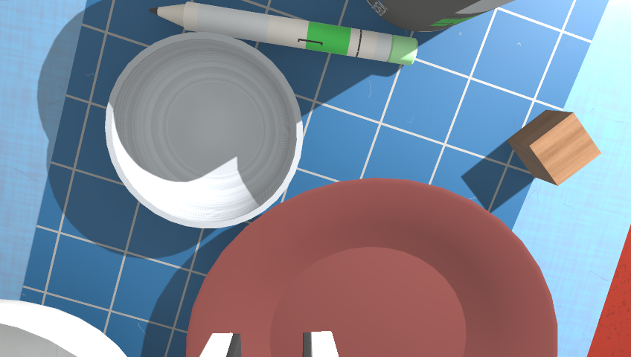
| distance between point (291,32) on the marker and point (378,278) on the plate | 14.2 centimetres |
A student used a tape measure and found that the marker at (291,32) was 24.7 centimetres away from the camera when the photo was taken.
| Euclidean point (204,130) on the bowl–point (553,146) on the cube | 19.3 centimetres |
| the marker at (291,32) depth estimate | 24.7 centimetres |
